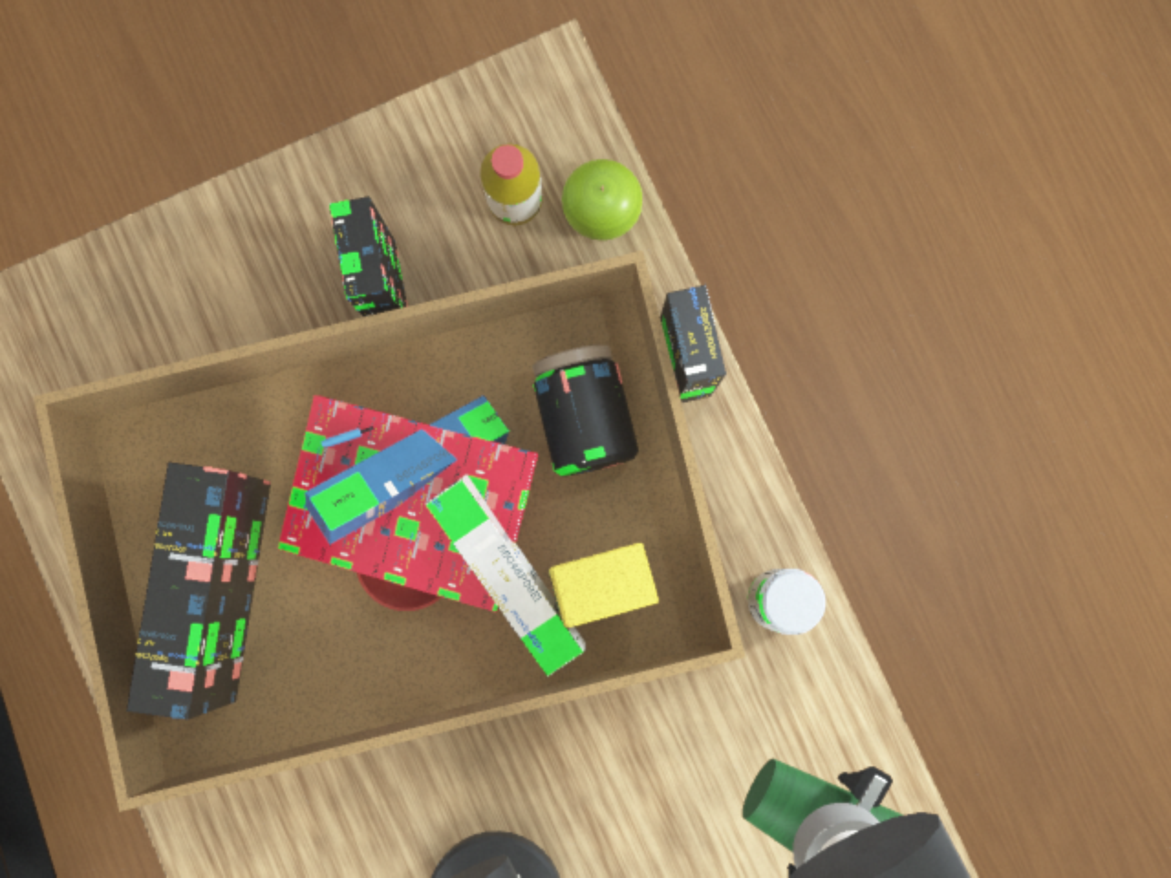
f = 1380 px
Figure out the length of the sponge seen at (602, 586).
Roughly 0.09 m

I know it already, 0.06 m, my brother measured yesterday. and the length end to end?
0.06 m

